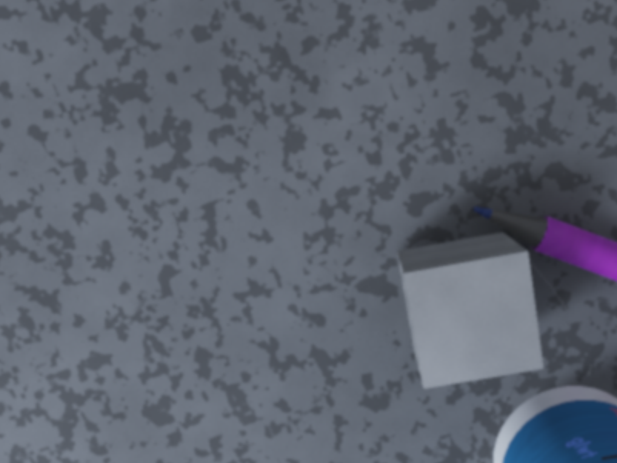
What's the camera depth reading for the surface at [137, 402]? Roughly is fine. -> Close to 30 centimeters.
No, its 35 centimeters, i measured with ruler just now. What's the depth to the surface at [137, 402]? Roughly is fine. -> It's 35 centimeters away.
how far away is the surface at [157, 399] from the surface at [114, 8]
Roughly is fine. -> Straight line: 18 centimeters.
